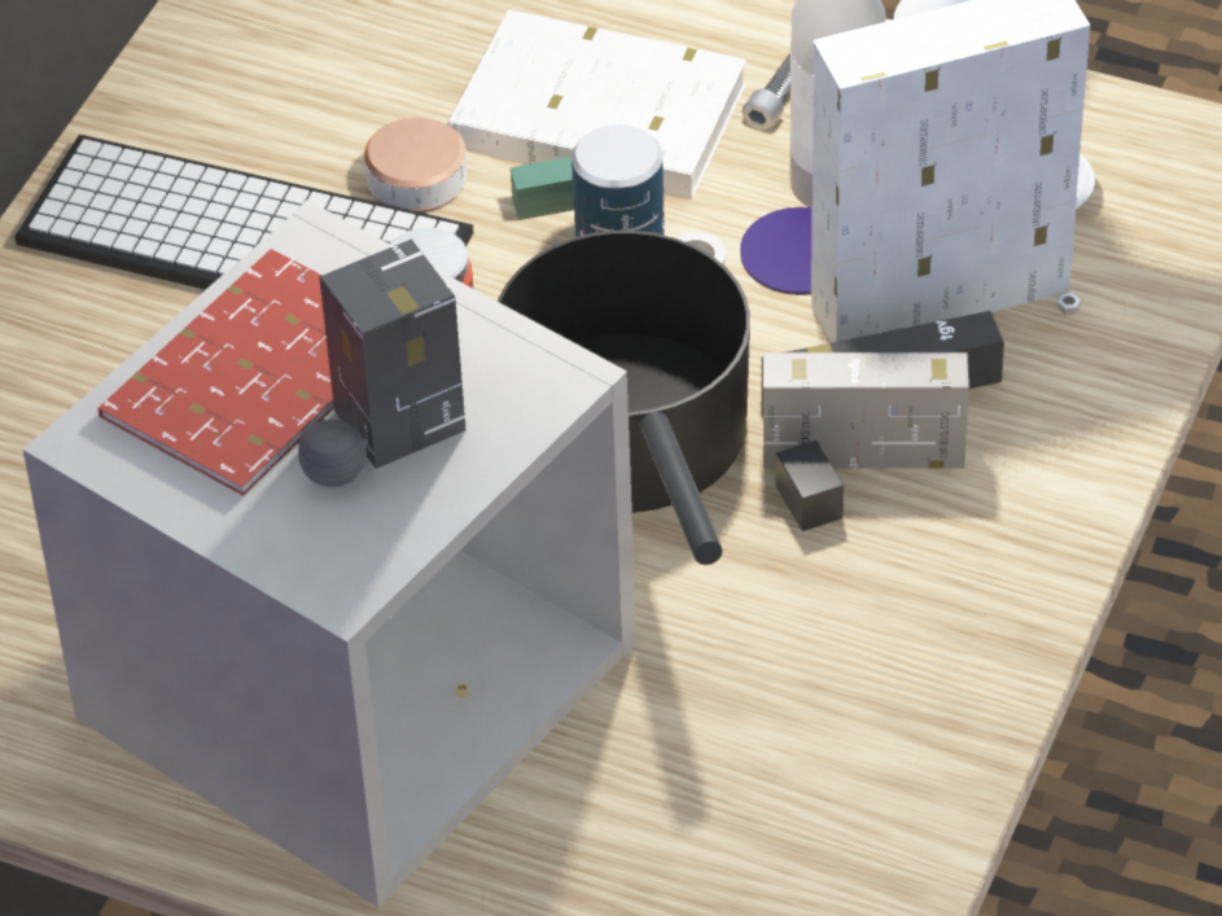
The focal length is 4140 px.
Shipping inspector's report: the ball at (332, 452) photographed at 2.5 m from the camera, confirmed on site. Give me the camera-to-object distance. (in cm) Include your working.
Depth: about 250.0 cm (given)
No estimate is needed, so the answer is 250.0 cm.
